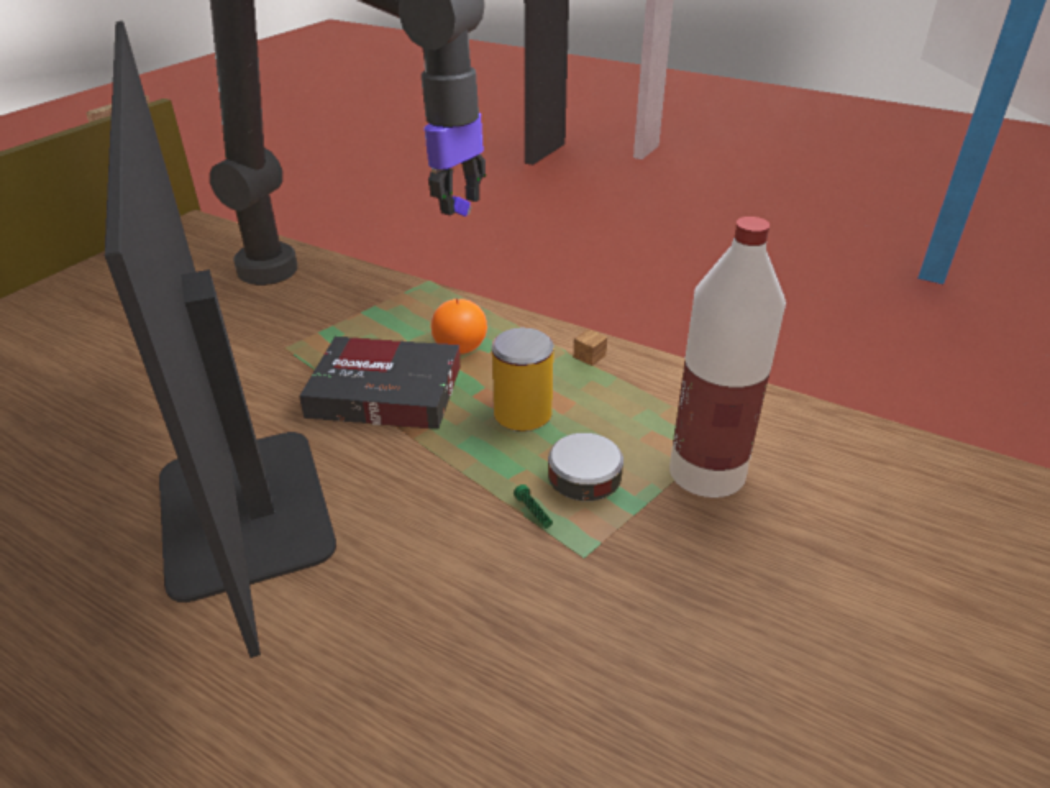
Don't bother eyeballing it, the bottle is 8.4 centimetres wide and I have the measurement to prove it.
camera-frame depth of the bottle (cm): 78.2
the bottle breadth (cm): 8.4
